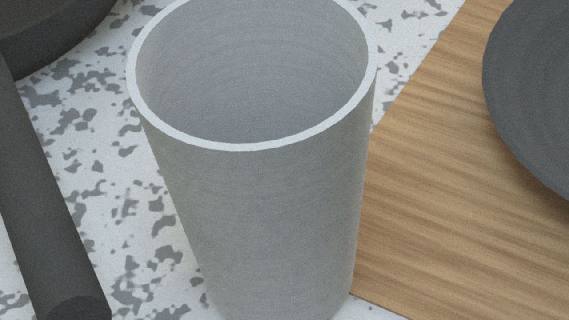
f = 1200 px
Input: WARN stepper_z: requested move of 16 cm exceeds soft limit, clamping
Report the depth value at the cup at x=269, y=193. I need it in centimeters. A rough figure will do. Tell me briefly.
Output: Roughly 36 cm.
